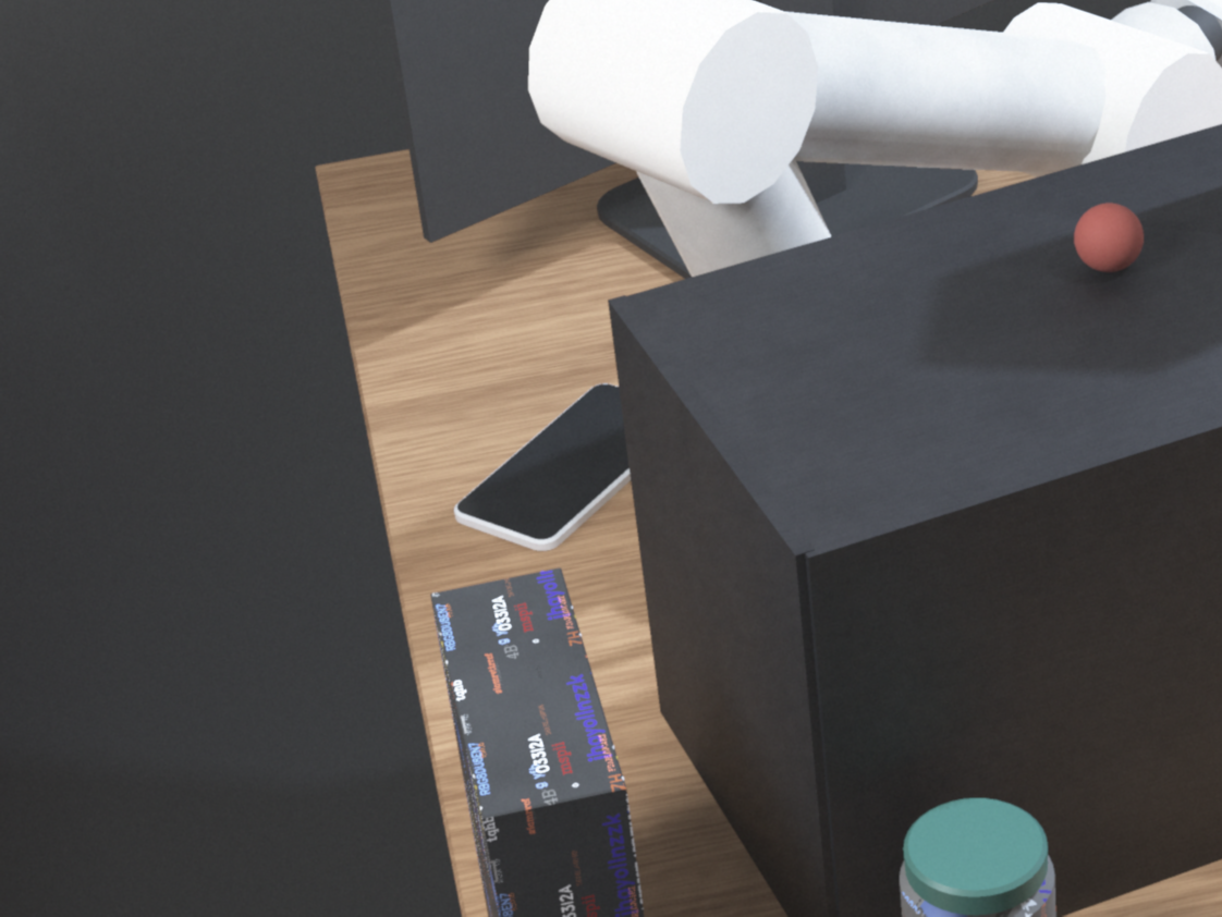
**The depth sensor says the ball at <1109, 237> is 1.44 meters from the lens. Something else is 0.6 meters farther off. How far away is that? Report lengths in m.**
Going by the figure you gave, it's 2.04 meters.

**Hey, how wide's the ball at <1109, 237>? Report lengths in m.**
0.03 meters wide.

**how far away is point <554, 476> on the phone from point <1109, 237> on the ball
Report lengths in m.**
0.47 meters

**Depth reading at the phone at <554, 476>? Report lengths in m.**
The camera is 1.8 meters from the phone at <554, 476>.

